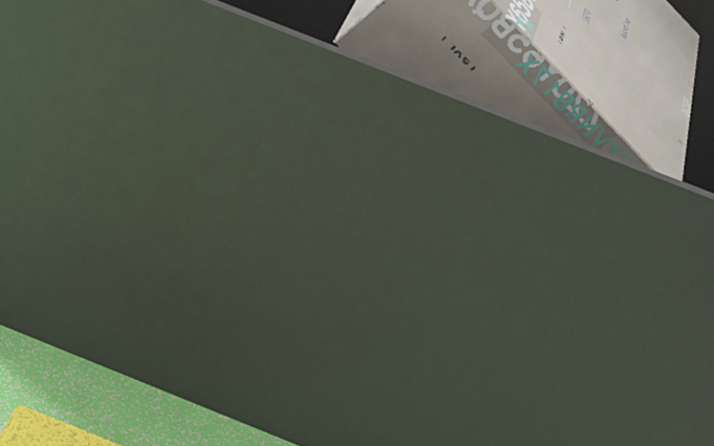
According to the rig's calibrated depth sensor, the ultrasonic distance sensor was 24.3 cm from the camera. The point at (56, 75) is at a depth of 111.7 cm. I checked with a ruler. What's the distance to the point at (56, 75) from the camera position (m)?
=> 1.117
